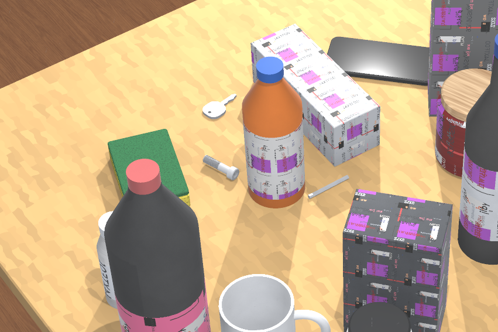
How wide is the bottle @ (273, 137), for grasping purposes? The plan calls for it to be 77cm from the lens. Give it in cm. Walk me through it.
Depth ≈ 161.1 cm
Edge pixels: (244, 134), (302, 130)
Apparent size = sqrt((302 - 244)^2 + (134 - 130)^2) = 58 px
Focal length ≈ 1430 px
Physical size = depth * apparent size / focal length = 161.1 * 58 / 1430 = 6.5 cm
